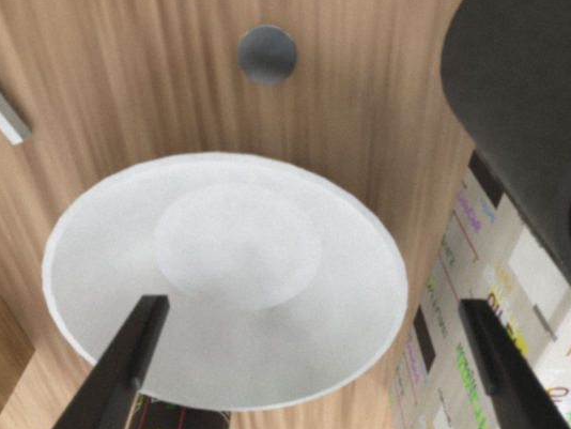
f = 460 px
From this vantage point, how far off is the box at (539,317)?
13.2cm

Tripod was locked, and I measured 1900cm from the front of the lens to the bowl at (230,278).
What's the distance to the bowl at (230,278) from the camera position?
1900cm can't be right. It looks like about 22.1cm.

